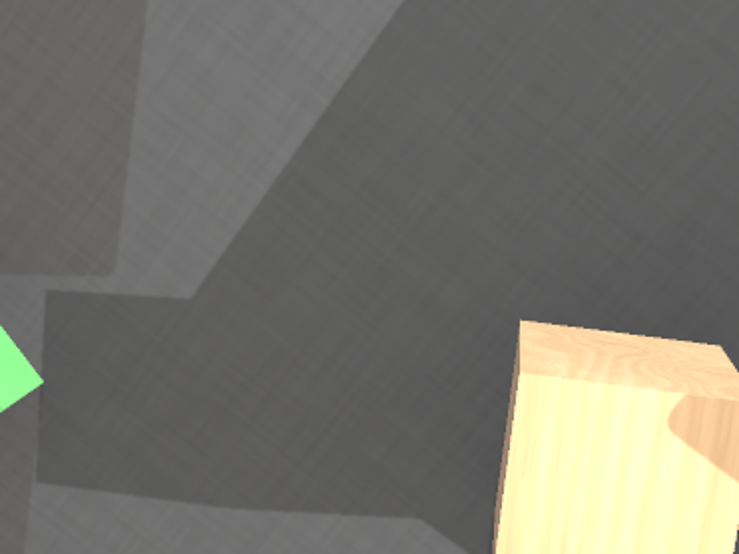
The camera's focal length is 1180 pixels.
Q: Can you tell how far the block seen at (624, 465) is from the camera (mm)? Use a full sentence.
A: Along the camera's viewing axis, the block seen at (624, 465) is 142 millimeters out.
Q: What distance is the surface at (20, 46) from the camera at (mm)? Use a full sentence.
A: Relative to the camera, the surface at (20, 46) sits at a depth of 172 millimeters.
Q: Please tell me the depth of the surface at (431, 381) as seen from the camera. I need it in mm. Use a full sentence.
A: The depth of the surface at (431, 381) is 174 millimeters.
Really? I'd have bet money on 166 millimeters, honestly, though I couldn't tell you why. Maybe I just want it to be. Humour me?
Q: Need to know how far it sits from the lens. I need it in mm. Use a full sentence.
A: The surface at (431, 381) has a depth from the camera of 174 millimeters.
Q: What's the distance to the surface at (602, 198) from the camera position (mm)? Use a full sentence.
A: The surface at (602, 198) sits 166 millimeters from the camera.
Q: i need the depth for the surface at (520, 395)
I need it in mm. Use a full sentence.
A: The range from the camera to the surface at (520, 395) is 142 millimeters.
